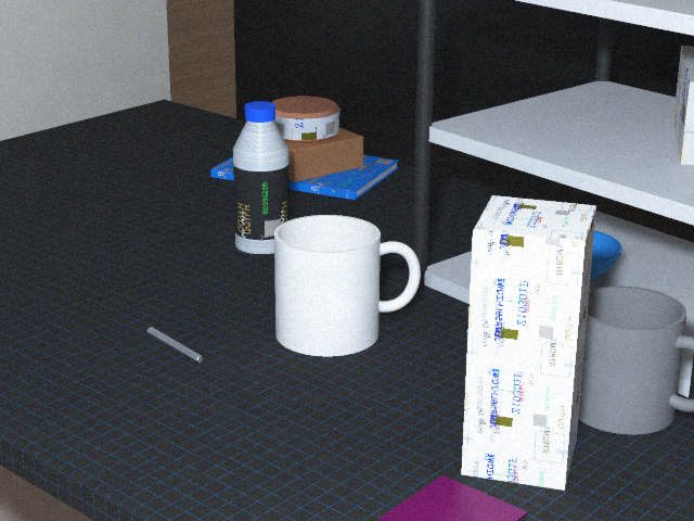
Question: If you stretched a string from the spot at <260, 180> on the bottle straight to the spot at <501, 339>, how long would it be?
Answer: about 0.461 m

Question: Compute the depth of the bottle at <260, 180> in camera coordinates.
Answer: about 1.263 m

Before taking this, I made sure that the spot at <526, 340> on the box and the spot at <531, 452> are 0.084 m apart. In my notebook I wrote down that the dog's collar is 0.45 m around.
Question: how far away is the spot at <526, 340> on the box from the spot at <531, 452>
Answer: 0.084 m

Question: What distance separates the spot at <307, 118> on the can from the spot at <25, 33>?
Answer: about 0.415 m

